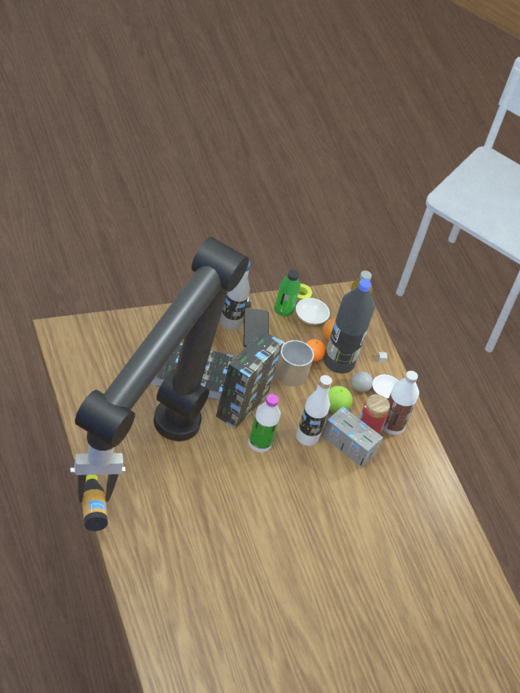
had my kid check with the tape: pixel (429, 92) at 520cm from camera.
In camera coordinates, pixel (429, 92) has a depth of 520cm.
